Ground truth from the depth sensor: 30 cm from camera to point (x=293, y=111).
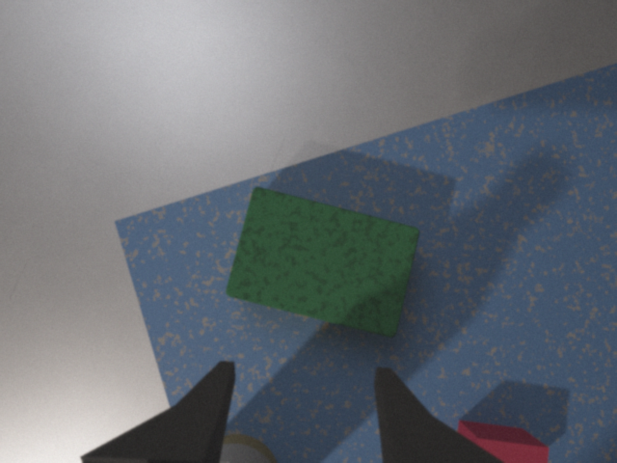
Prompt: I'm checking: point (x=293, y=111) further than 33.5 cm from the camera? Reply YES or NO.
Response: NO

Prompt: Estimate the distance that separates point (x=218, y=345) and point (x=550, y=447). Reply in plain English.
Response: Going straight from point (x=218, y=345) to point (x=550, y=447) covers 24.7 cm.

